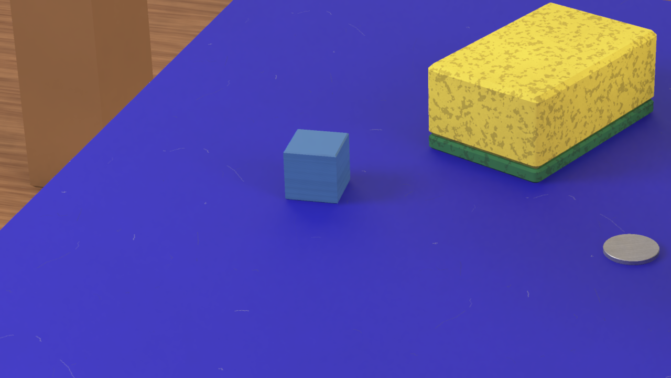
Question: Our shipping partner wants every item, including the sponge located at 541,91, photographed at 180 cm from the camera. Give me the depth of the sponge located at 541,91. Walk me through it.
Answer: Physical size ≈ 10.6 cm
Endpoints: (435, 149), (655, 34)
Apparent size = sqrt((655 - 435)^2 + (149 - 34)^2) = 248 px
Focal length ≈ 2020 px
Depth = focal length * physical size / apparent size = 2020 * 10.6 / 248 = 86.3 cm
